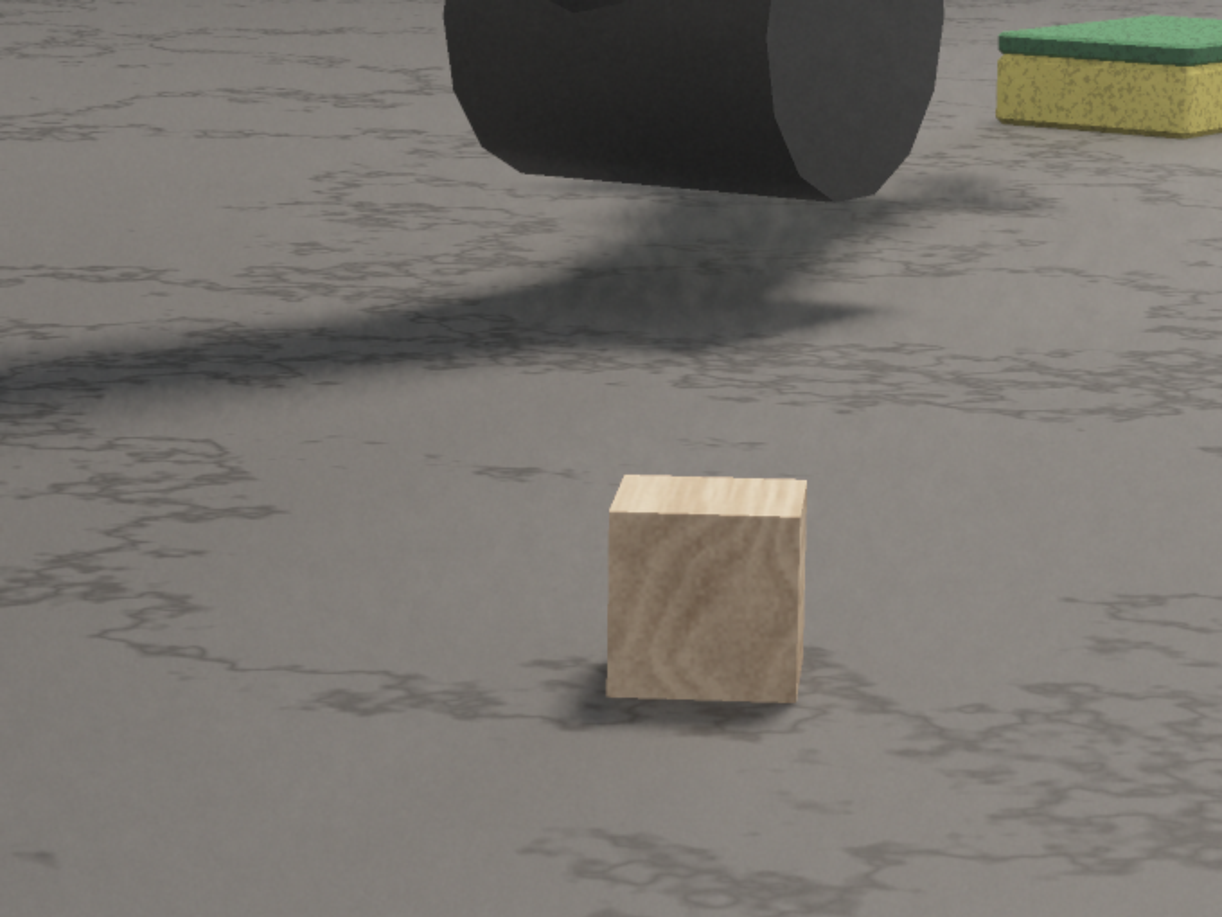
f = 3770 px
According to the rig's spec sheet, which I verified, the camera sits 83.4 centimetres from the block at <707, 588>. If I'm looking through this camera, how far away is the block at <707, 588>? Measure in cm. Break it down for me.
Depth: about 83.4 cm, as given
Answer: 83.4 cm
